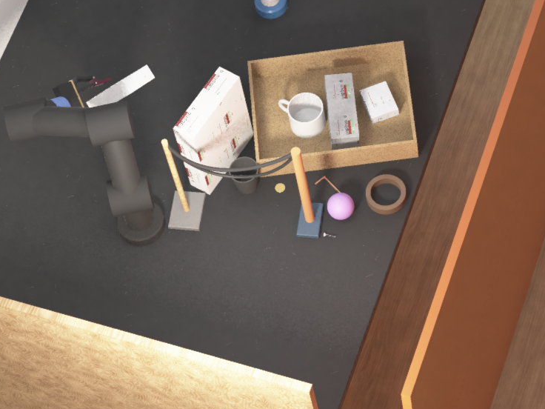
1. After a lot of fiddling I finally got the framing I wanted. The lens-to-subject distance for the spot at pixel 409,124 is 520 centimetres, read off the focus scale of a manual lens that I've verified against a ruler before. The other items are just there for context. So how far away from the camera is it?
520 centimetres.
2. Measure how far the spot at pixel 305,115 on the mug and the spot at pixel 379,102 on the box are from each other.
About 20 centimetres.
